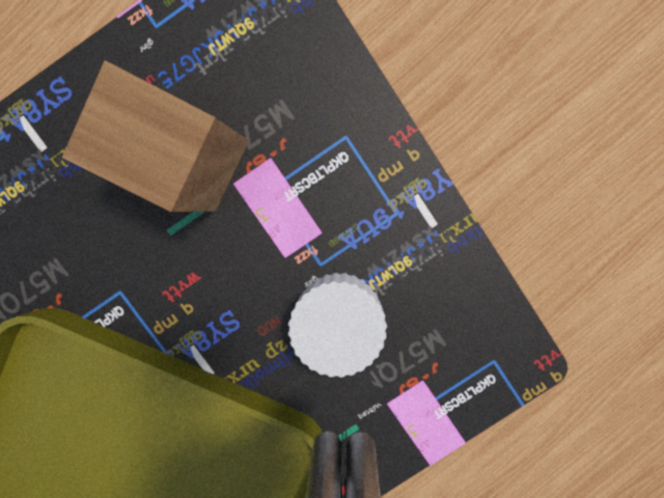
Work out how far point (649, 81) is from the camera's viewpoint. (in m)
0.242 m.

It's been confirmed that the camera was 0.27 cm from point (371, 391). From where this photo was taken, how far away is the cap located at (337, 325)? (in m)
0.234 m.

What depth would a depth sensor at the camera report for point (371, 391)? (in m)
It looks closer to 0.269 m, so I'd double-check that 0.27 cm.

